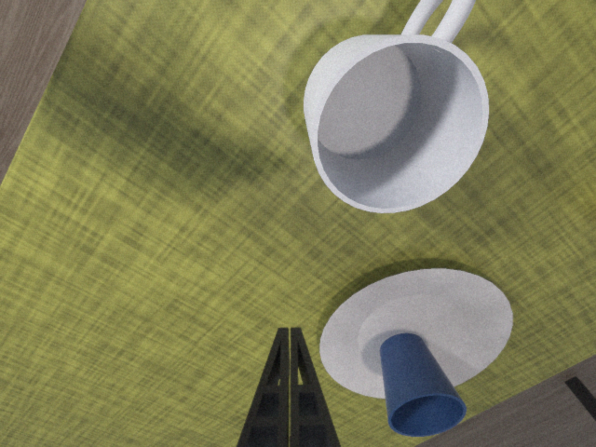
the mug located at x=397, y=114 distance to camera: 23.9 centimetres
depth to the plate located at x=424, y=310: 34.3 centimetres
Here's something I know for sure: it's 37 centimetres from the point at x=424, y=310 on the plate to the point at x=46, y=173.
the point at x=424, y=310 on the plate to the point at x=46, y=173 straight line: 37 centimetres
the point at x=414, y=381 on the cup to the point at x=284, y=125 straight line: 25.8 centimetres
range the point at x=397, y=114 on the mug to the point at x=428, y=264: 15.3 centimetres
